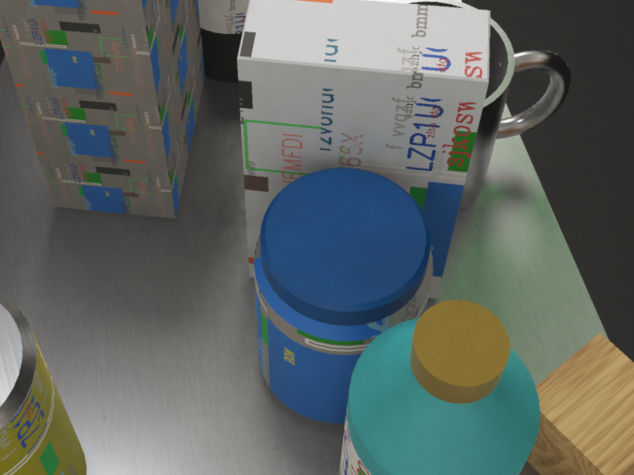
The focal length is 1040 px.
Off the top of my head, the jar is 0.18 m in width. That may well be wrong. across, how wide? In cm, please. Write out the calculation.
Depth ≈ 40.9 cm
Edge pixels: (256, 295), (427, 295)
Size in the image = 427 − 256 = 171 px
Physical size = depth × size in the image ÷ focal length = 40.9 × 171 ÷ 1040 = 6.7 cm
